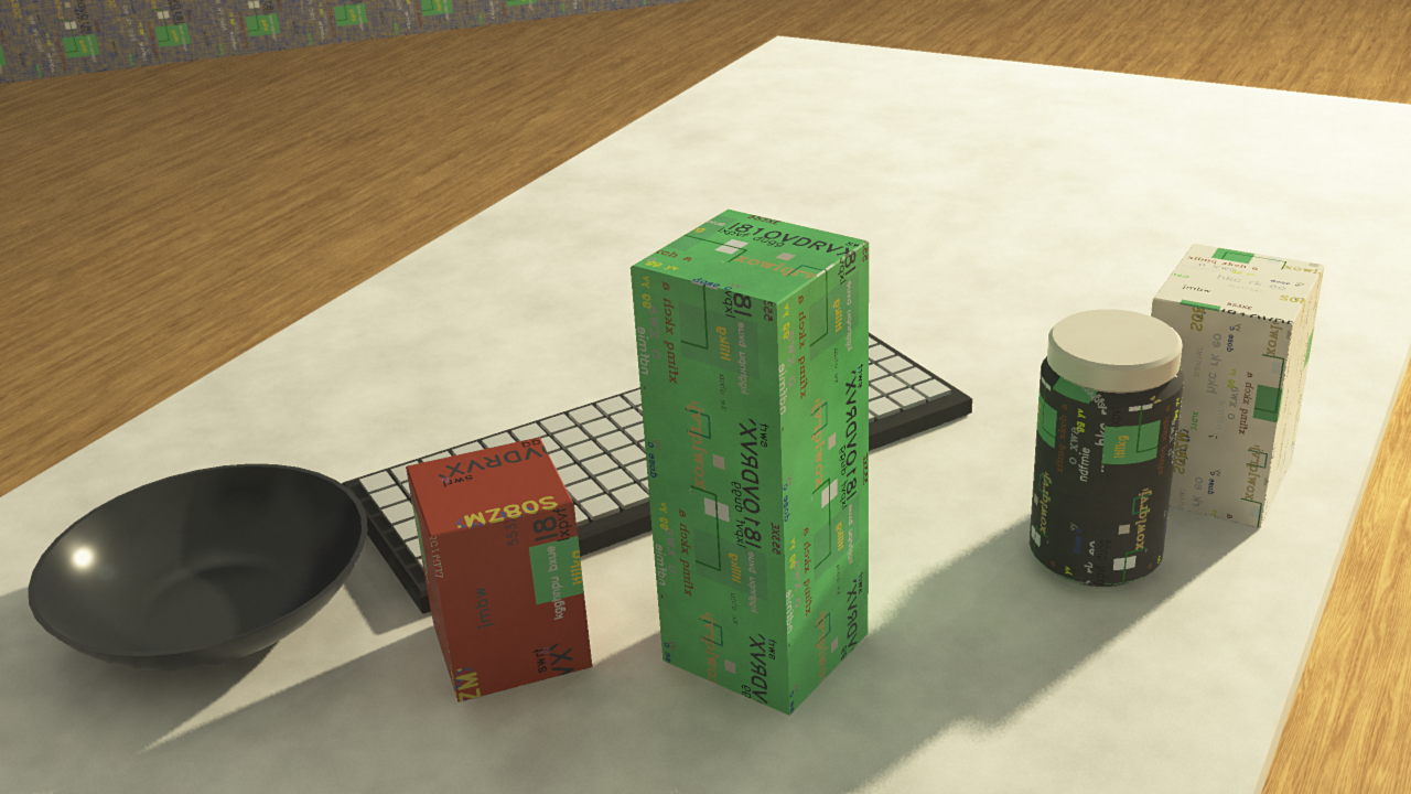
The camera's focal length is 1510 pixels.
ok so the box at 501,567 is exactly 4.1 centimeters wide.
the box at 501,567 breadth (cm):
4.1
